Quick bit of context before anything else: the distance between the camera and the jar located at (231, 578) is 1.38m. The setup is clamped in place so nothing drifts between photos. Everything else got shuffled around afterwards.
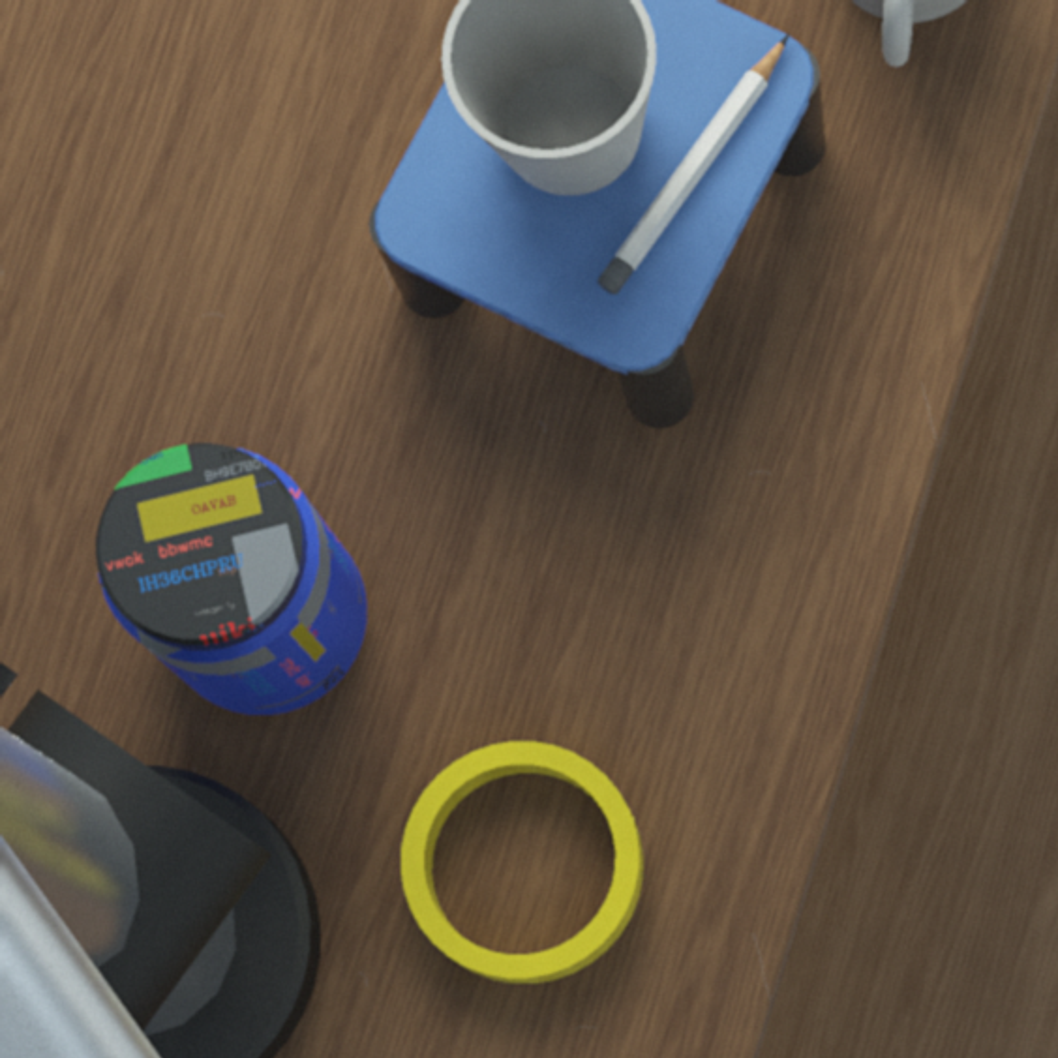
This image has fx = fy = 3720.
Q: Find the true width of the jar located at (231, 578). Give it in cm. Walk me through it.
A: Distance from the camera ≈ 138.0 cm (your figure)
Endpoints: (156, 654), (309, 501)
Size in the image = √((309 − 156)² + (654 − 501)²) = 216 px
Physical size = distance from the camera × size in the image / focal length = 138.0 × 216 / 3720 = 8.0 cm
